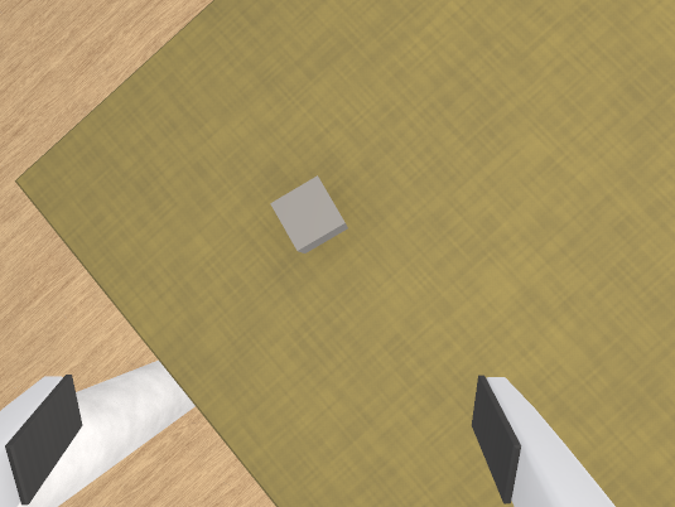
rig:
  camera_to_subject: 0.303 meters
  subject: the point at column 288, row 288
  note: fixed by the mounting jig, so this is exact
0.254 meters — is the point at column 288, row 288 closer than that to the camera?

No

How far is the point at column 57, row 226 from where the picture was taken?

0.317 meters

